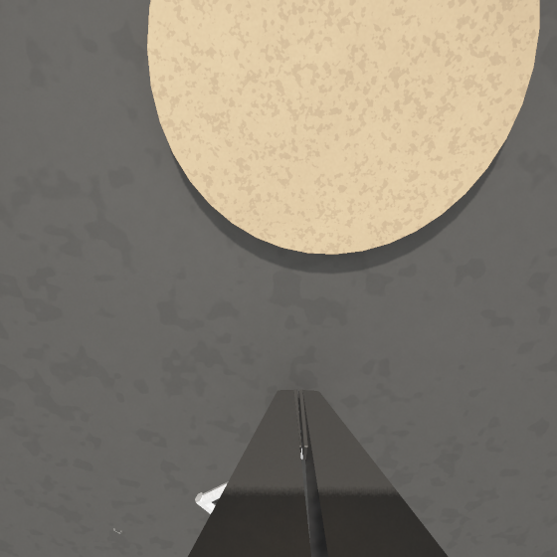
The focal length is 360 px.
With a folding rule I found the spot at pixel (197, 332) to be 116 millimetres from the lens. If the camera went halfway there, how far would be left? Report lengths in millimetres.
58 millimetres
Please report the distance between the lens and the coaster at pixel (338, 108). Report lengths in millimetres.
84 millimetres
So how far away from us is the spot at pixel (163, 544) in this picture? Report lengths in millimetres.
167 millimetres
